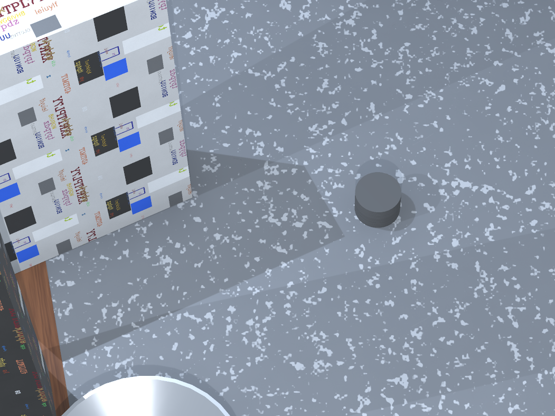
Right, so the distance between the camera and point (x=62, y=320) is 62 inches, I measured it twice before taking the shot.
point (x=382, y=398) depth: 60 inches
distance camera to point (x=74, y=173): 59 inches
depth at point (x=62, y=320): 62 inches
